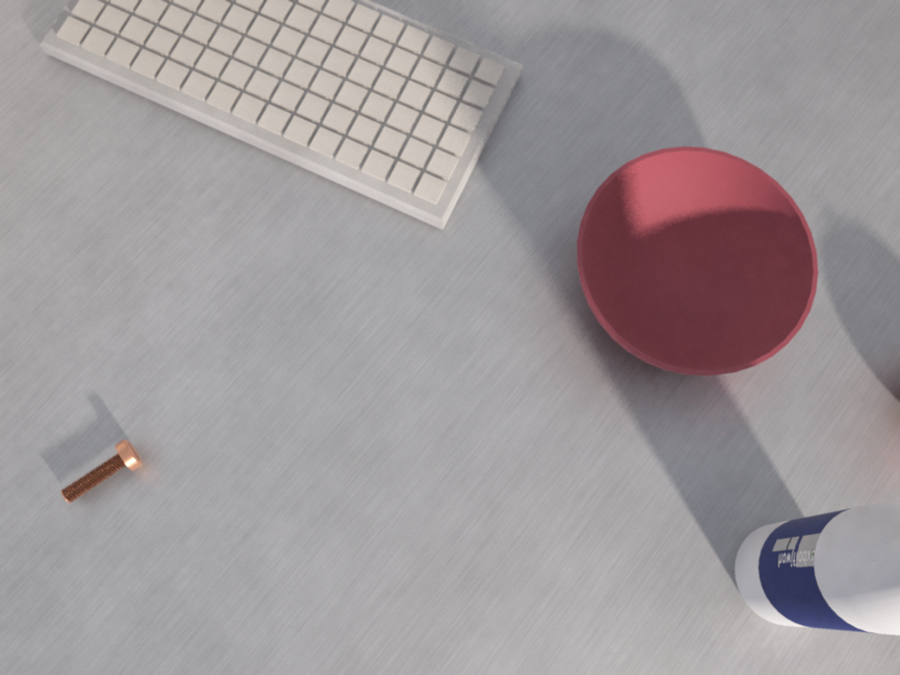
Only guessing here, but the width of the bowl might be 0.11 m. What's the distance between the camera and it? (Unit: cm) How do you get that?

Actual size ~ 14.6 cm
Edges: (577, 261), (817, 261)
Size in the image = 817 - 577 = 240 px
Focal length ~ 920 px
Depth = focal length * actual size / size in the image = 920 * 14.6 / 240 = 56.0 cm
